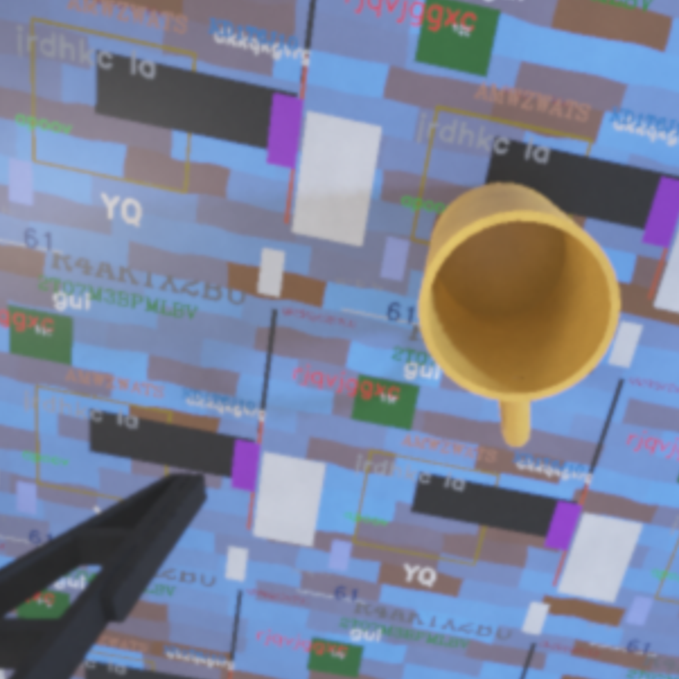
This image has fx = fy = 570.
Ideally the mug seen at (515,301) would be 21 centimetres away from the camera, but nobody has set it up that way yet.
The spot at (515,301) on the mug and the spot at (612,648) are 23 centimetres apart.
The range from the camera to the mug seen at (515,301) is 27 centimetres.
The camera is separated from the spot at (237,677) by 39 centimetres.
